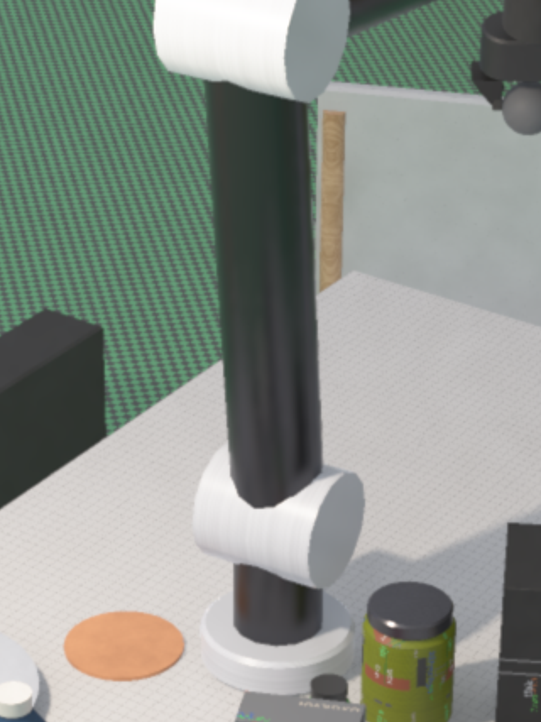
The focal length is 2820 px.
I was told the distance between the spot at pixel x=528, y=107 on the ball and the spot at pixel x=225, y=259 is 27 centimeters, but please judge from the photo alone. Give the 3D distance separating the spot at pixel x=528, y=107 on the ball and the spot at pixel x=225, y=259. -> Around 52 centimeters
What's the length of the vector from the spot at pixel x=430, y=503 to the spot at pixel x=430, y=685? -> Around 39 centimeters
